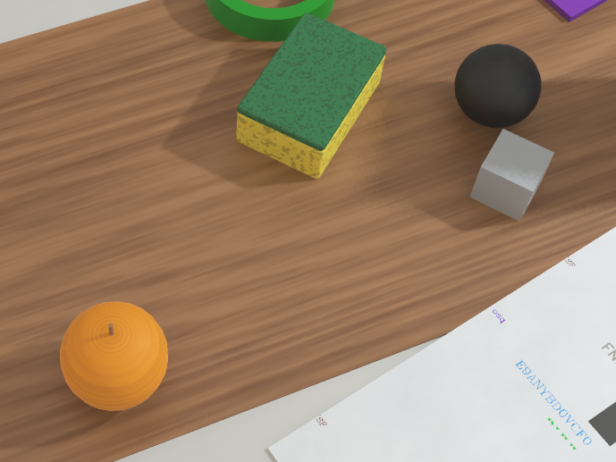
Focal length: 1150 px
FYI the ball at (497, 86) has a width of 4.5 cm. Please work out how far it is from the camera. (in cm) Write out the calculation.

Physical size: about 4.5 cm, as given
Edge pixels: (454, 85), (541, 85)
Apparent size = 541 - 454 = 87 px
Depth = focal length * physical size / apparent size = 1150 * 4.5 / 87 = 59.5 cm
